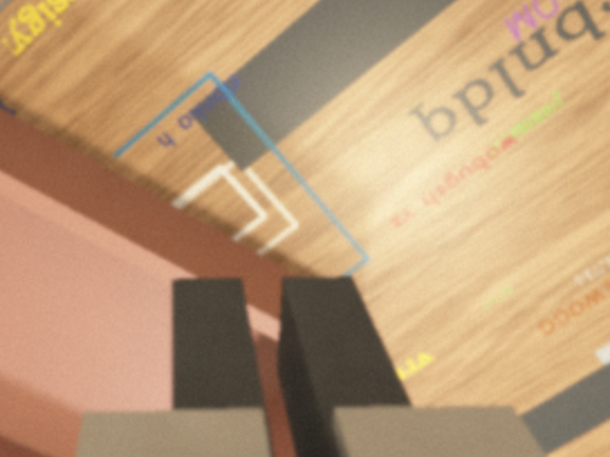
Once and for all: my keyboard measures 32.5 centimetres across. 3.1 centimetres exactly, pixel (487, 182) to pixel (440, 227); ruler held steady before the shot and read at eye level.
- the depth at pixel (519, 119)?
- About 36.2 centimetres.
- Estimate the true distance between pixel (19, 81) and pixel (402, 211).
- About 19.6 centimetres.
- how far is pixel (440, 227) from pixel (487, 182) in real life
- 3.1 centimetres.
